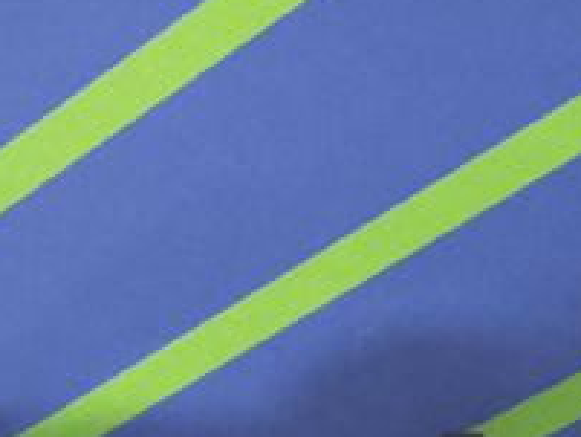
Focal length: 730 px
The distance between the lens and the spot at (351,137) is 0.12 metres.
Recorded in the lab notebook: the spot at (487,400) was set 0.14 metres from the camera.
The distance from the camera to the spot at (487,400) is 0.14 metres.
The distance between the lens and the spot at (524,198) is 0.128 metres.
